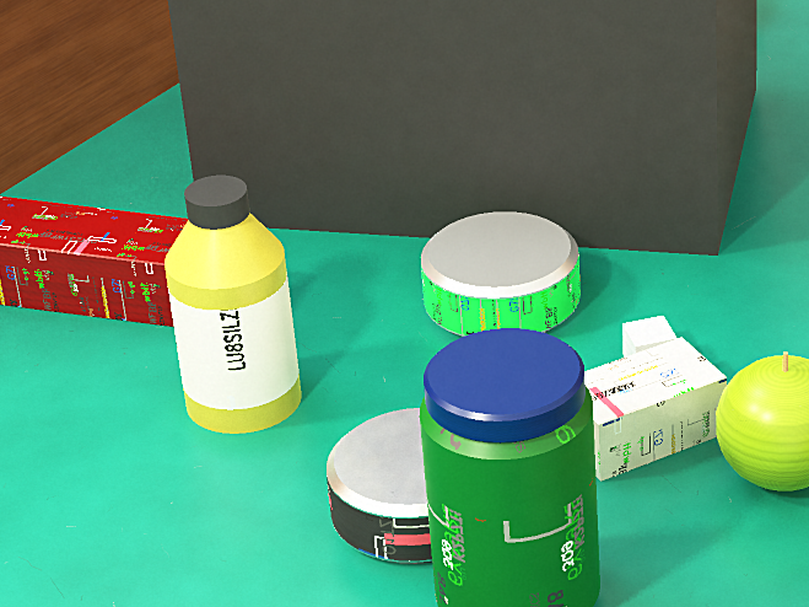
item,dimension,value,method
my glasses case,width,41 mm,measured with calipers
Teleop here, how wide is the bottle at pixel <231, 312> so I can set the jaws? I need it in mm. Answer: 57 mm
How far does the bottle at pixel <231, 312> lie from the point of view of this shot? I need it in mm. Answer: 1197 mm
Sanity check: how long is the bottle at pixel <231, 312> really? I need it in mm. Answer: 133 mm
